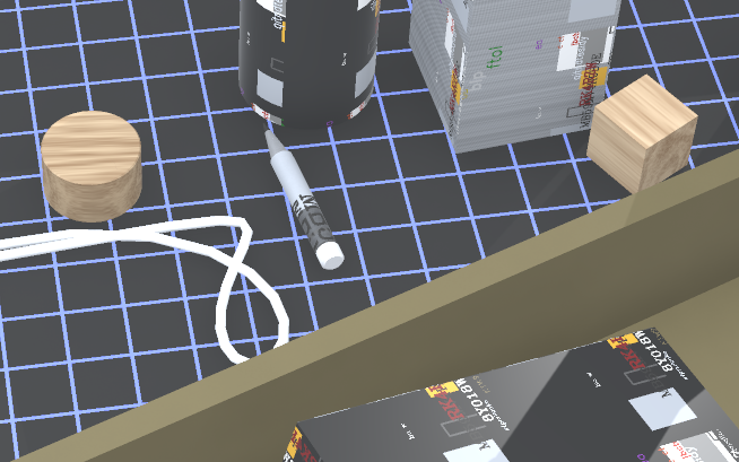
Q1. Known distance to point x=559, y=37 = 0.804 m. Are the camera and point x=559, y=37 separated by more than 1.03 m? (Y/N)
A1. N

